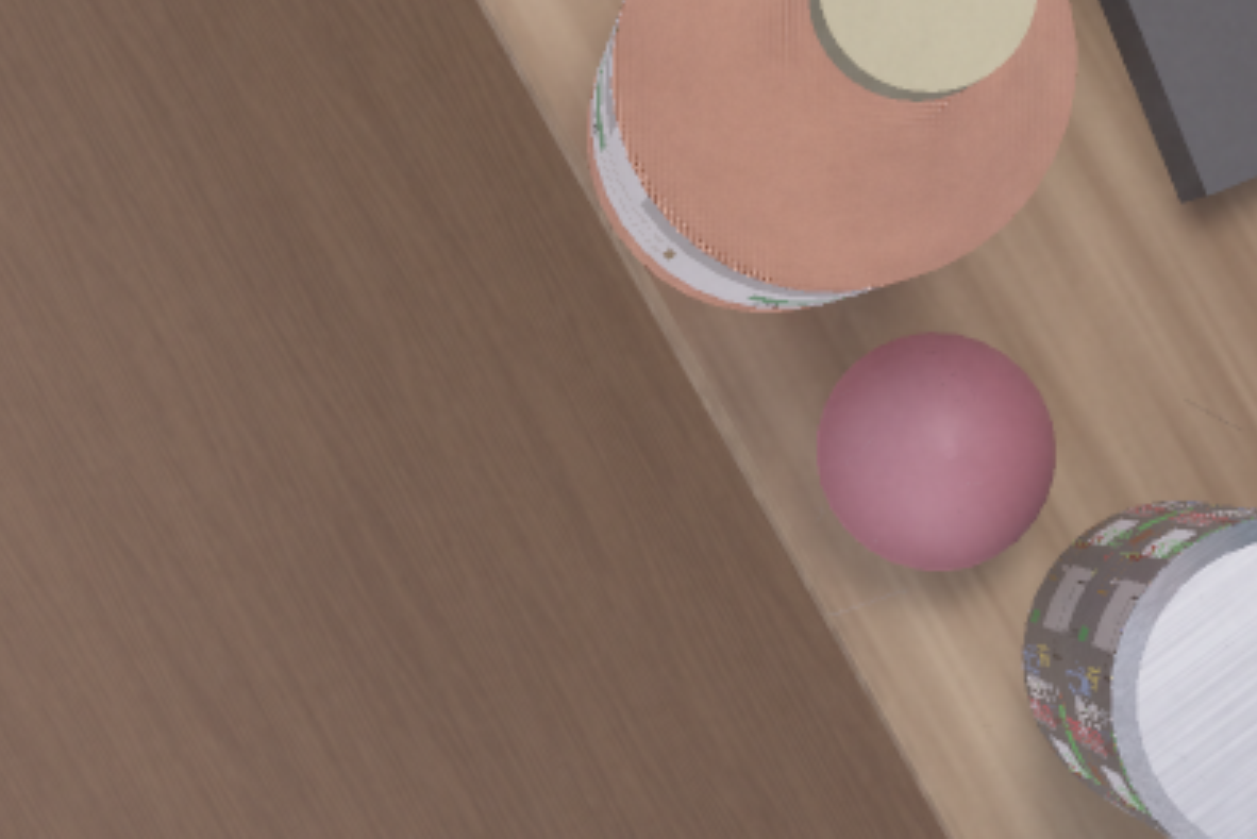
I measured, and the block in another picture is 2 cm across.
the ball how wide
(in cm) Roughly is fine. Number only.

5

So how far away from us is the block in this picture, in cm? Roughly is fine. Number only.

81

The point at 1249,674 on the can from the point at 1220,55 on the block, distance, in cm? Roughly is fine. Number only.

15

